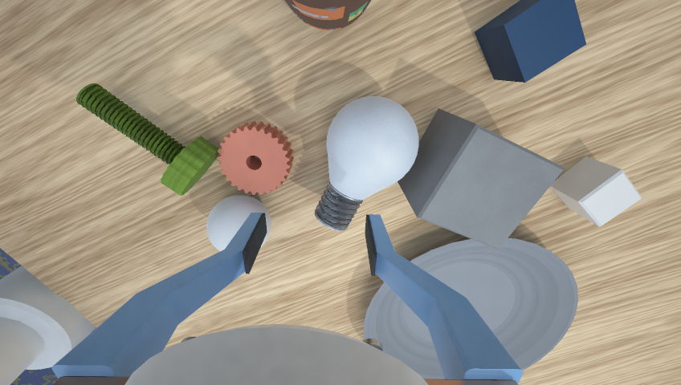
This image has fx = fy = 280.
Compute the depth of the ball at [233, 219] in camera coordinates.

17.6 cm

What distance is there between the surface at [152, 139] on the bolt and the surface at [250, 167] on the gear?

5.8 cm

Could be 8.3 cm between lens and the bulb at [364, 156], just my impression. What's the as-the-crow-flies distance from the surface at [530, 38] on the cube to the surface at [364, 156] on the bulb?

10.3 cm

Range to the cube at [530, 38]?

14.1 cm

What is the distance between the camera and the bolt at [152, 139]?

16.5 cm

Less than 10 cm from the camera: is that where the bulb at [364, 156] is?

no

